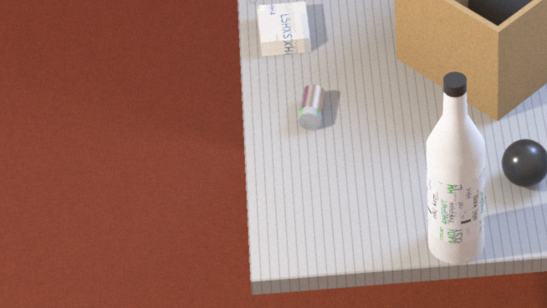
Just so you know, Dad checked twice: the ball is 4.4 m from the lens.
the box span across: 0.1 m.
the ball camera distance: 4.4 m.
